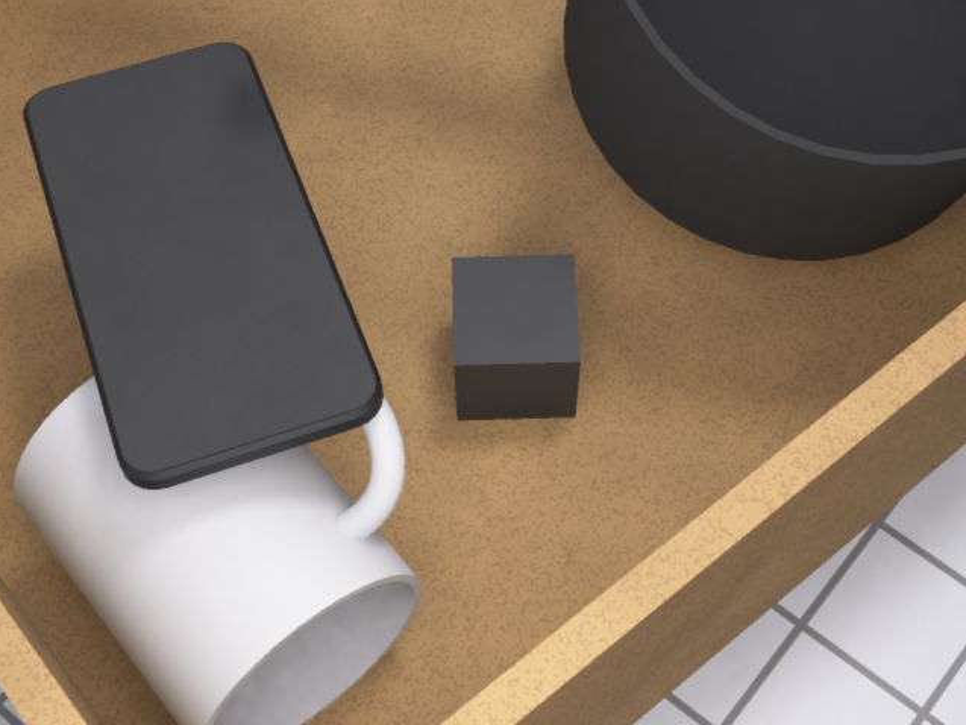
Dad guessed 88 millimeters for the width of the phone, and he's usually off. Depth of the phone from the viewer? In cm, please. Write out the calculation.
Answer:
Physical span ≈ 7.5 cm
Edge pixels: (74, 297), (319, 227)
Span in pixels = √((319 - 74)² + (297 - 227)²) = 255 px
Focal length ≈ 1560 px
Distance = focal length · physical span / span in pixels = 1560 · 7.5 / 255 = 45.9 cm
